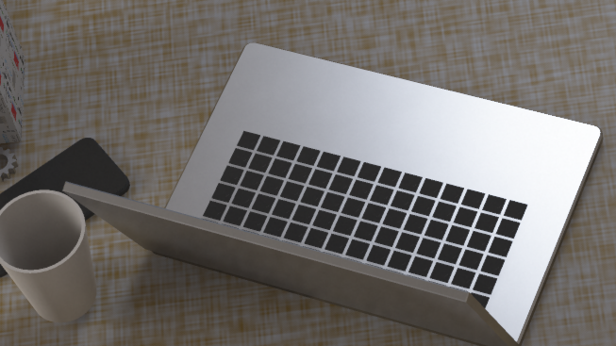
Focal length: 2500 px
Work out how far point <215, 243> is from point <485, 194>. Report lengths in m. About 0.27 metres.
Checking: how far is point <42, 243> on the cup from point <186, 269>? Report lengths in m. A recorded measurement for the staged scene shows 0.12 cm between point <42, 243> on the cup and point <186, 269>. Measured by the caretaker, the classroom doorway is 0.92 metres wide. Roughly 0.12 metres. The 0.12 cm figure must have the wrong number or unit.
